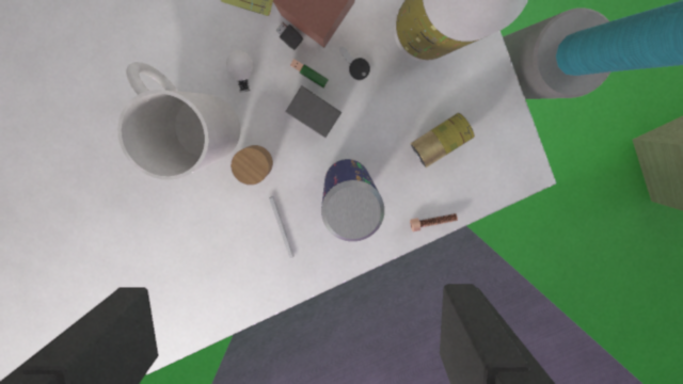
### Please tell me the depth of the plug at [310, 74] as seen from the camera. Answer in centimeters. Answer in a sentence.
The camera is separated from the plug at [310, 74] by 39.8 centimeters.

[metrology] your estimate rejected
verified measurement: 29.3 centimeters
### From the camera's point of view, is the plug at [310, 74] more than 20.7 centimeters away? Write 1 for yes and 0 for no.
1

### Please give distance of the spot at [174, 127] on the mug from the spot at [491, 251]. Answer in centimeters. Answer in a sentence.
The straight-line distance between the spot at [174, 127] on the mug and the spot at [491, 251] is 60.4 centimeters.

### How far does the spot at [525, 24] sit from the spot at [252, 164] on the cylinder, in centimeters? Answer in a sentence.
The direct distance between the spot at [252, 164] on the cylinder and the spot at [525, 24] works out to 90.2 centimeters.

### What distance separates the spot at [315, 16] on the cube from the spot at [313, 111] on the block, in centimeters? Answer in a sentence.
As the crow flies, the spot at [315, 16] on the cube to the spot at [313, 111] on the block is 6.6 centimeters.

